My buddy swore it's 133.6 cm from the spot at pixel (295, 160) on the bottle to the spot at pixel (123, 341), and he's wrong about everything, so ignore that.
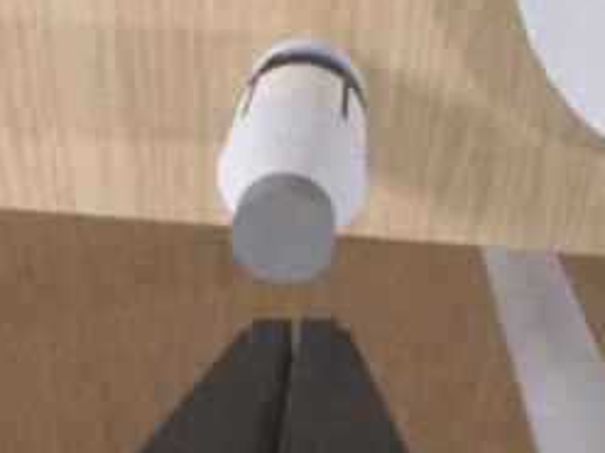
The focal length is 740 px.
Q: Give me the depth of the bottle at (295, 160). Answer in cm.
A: 22.3 cm
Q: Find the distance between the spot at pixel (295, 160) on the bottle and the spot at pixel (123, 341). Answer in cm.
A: 117.9 cm
